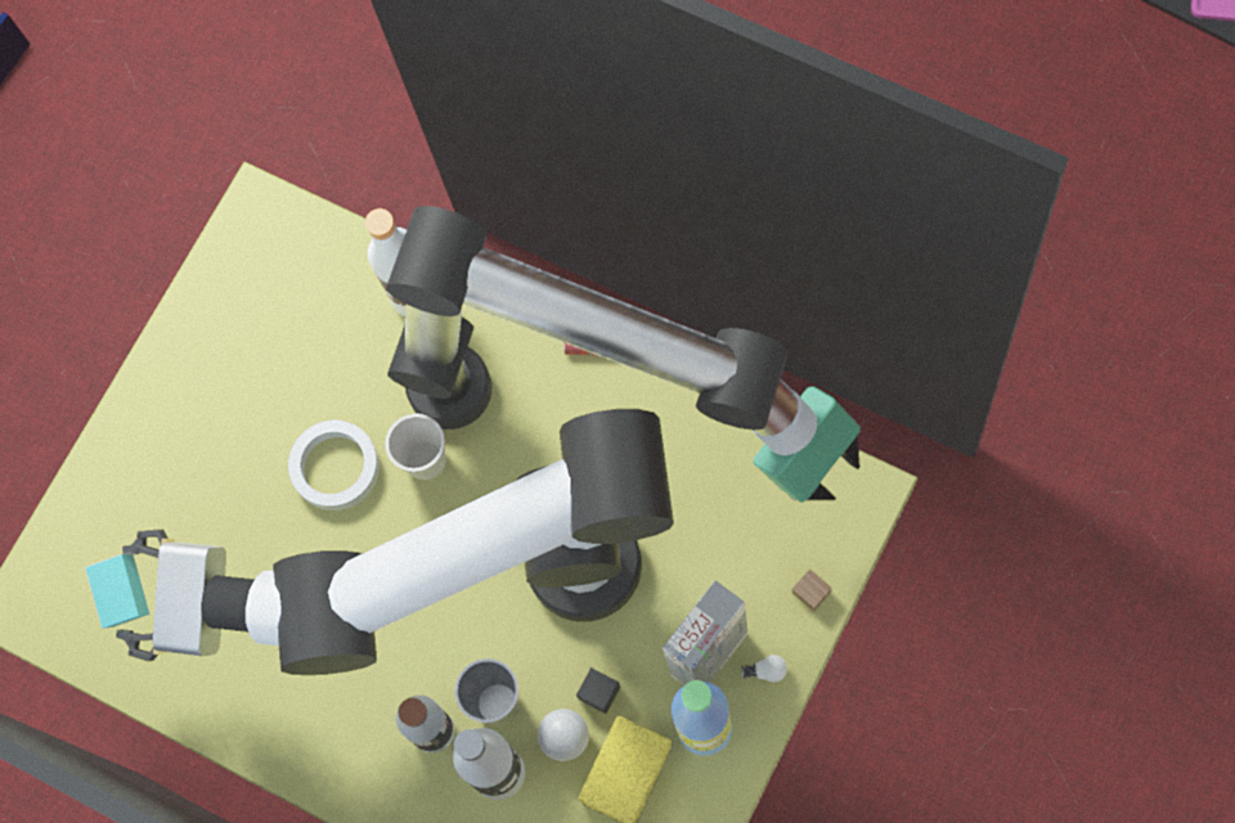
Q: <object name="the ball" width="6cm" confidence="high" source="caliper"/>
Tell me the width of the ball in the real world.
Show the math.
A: Real size = 6.0 cm (given)
Answer: 6.0 cm
